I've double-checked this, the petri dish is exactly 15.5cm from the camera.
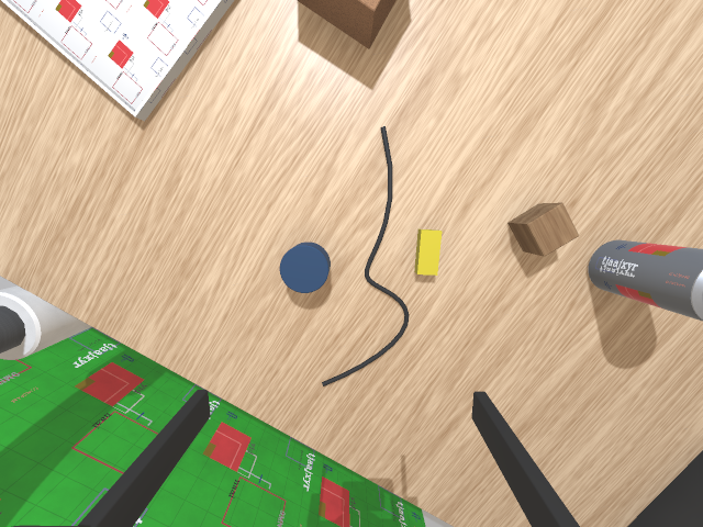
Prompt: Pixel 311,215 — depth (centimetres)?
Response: 35.9

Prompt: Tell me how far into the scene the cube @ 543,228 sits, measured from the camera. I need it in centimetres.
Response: 32.2

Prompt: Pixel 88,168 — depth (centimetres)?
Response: 34.6

